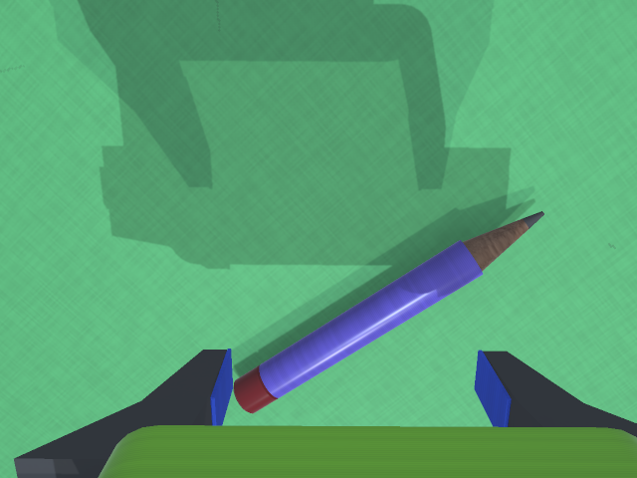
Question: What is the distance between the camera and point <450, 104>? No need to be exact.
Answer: 18 centimeters.

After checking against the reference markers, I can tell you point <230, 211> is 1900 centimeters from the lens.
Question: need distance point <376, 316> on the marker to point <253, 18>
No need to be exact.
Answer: Estimated: 11 centimeters.

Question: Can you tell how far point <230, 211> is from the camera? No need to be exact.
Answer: It looks closer to 19 centimeters, so I'd double-check that 1900 centimeters.

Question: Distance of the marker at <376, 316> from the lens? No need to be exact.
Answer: Approximately 19 centimeters.

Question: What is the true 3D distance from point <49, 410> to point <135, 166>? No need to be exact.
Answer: Somewhere around 11 centimeters.

